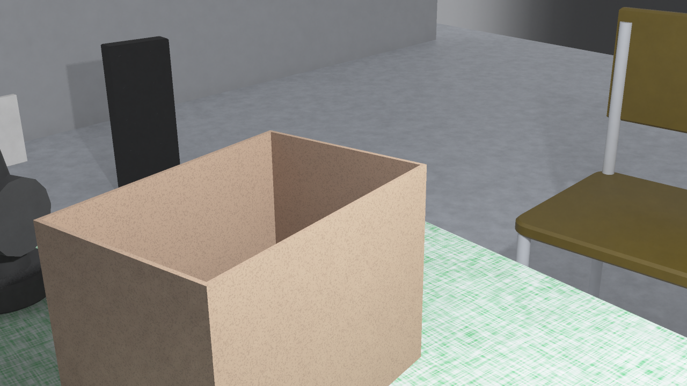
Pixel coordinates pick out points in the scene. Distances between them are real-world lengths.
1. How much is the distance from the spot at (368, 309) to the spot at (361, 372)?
6.5 centimeters
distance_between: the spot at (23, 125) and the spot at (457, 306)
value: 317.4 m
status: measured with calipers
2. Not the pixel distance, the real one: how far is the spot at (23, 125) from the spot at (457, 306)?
It looks closer to 317.4 centimeters, so I'd double-check that 317.4 m.
